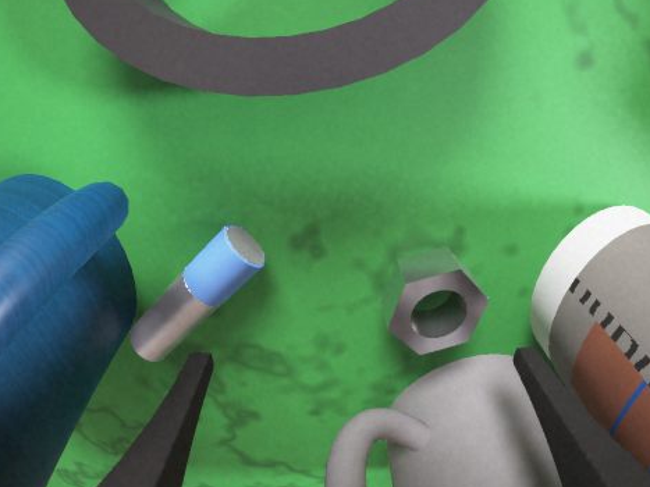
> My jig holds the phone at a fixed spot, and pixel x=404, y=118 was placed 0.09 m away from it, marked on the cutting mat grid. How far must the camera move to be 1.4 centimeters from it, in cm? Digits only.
7.6
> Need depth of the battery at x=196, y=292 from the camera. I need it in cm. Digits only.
9.4
